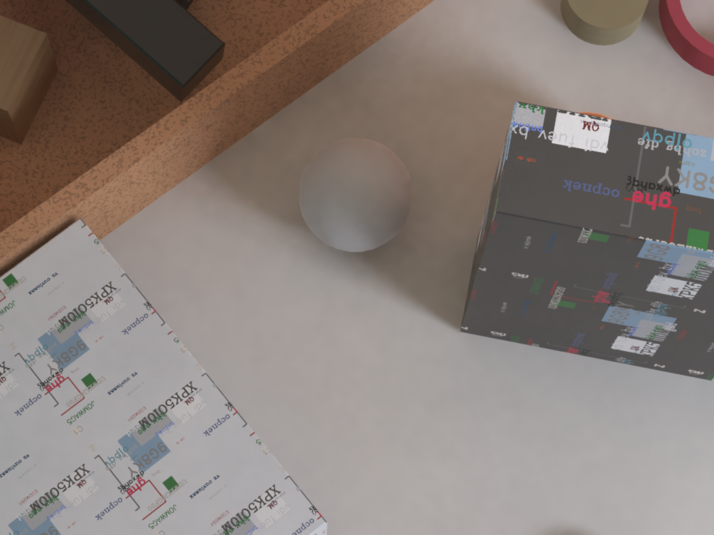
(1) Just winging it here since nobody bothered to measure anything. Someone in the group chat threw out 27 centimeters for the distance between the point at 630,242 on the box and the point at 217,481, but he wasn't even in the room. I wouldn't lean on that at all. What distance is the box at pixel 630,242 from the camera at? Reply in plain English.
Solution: Its depth is about 90.5 centimeters.
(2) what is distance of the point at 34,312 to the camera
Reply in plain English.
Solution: 103.8 centimeters.
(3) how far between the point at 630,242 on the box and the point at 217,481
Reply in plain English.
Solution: It's about 26.6 centimeters.
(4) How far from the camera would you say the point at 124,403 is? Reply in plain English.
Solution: Close to 102.4 centimeters.
